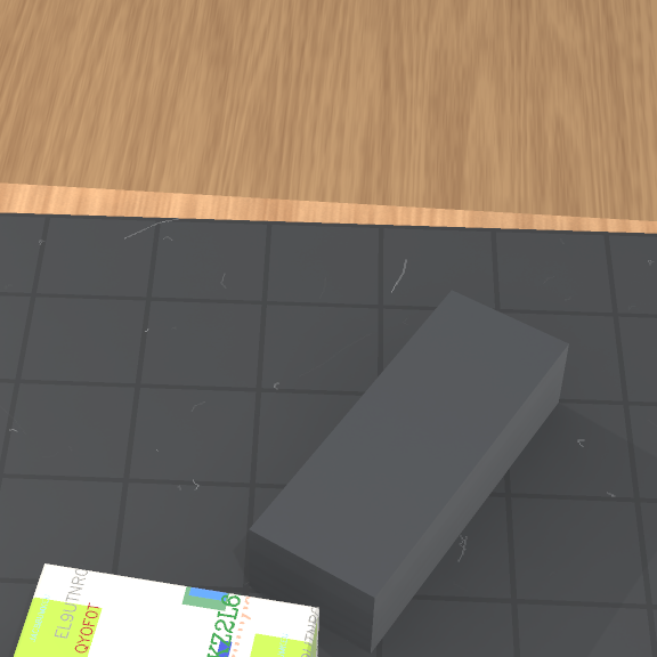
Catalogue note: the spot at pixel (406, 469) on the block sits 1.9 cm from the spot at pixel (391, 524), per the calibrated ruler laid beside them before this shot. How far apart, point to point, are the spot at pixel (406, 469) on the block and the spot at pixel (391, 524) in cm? That's given as 1.9 cm.
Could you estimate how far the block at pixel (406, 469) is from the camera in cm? Depth: 49.9 cm.
